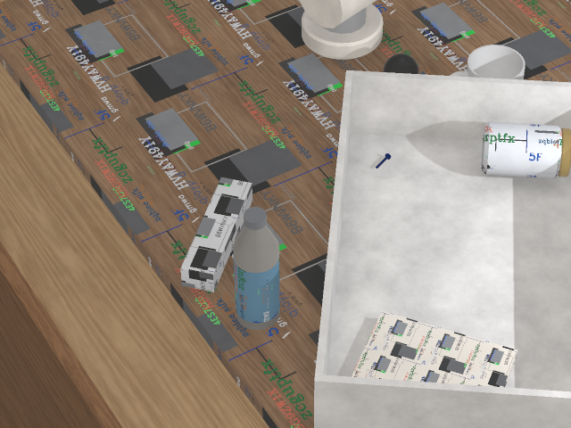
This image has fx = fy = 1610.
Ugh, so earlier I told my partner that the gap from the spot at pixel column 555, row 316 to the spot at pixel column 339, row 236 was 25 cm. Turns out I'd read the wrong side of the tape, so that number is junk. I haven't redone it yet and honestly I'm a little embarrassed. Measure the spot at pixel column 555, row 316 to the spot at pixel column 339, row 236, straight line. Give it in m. 0.32 m
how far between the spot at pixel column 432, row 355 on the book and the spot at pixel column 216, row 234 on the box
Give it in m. 0.36 m
